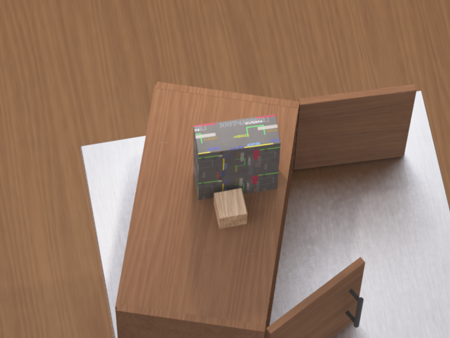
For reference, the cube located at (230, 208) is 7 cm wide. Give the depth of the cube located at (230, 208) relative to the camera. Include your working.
Real size = 7.0 cm (from the question)
Edges: (215, 211), (245, 205)
Size in the image = √((245 - 215)² + (211 - 205)²) = 31 px
Focal length ≈ 2480 px
Distance = focal length × real size / size in the image = 2480 × 7.0 / 31 = 560.0 cm
